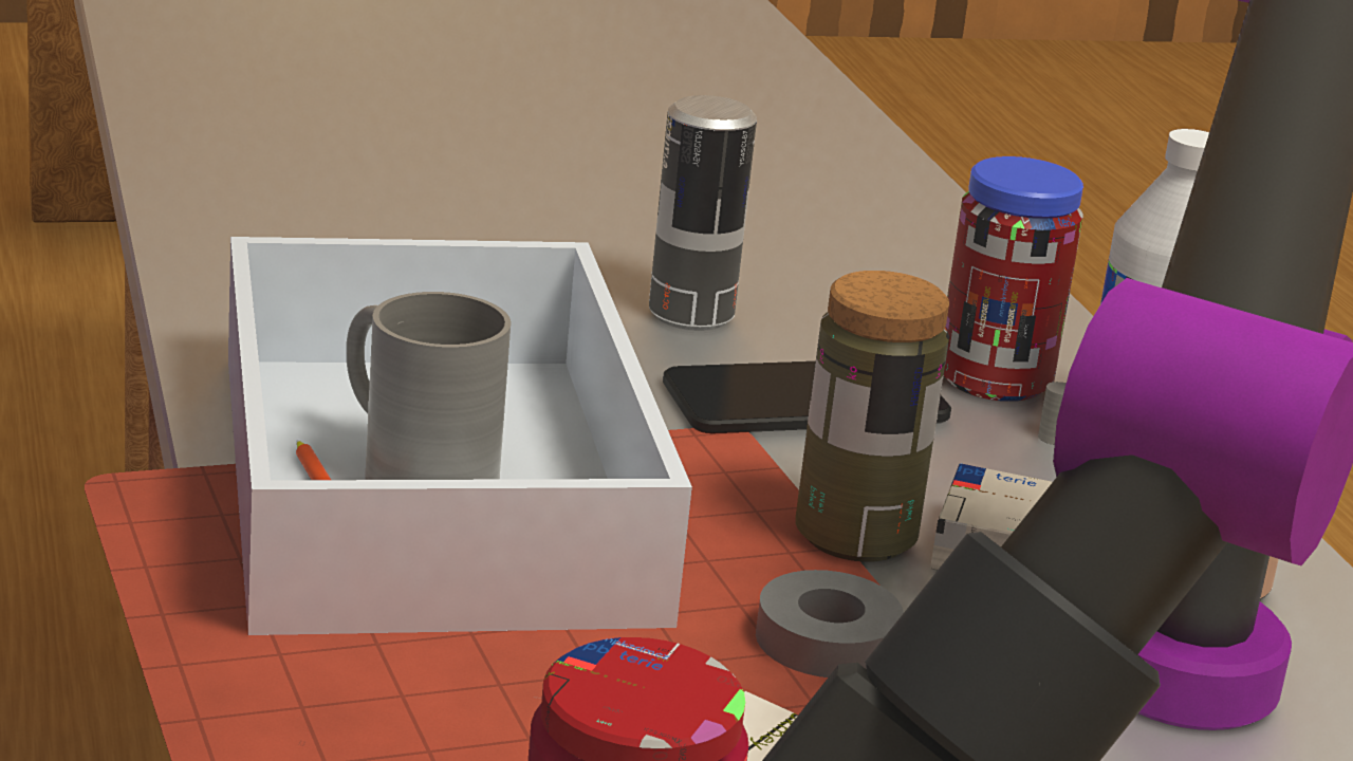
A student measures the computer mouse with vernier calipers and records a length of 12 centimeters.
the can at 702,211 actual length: 14 centimeters
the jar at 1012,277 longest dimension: 14 centimeters
